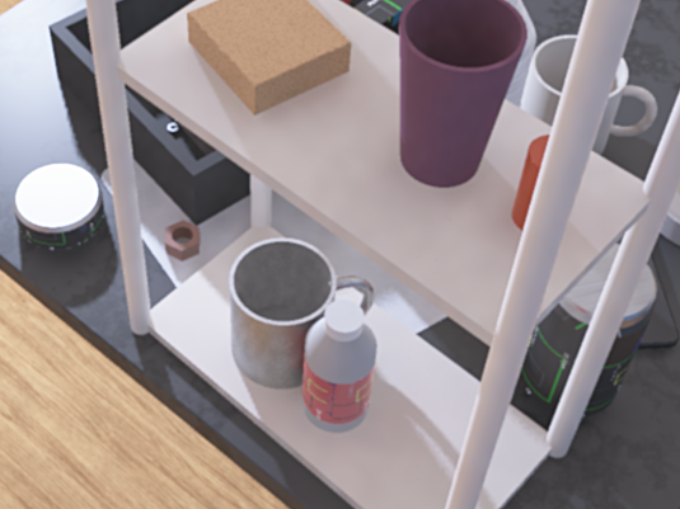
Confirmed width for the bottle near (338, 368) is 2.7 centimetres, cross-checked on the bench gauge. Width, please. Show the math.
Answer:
Physical span ≈ 2.7 cm (as stated)
So the width is 2.7 cm.
